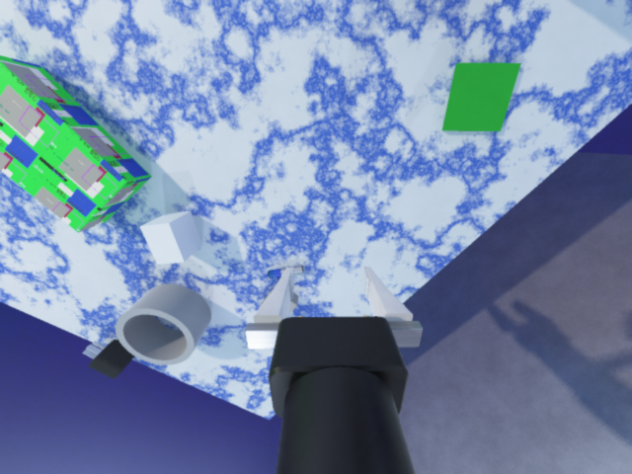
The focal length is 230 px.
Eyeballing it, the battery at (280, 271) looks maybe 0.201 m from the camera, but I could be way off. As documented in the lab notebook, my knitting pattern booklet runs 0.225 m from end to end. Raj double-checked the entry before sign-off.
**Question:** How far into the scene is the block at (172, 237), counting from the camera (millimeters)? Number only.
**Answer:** 229

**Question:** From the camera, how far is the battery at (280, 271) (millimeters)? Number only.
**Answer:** 281

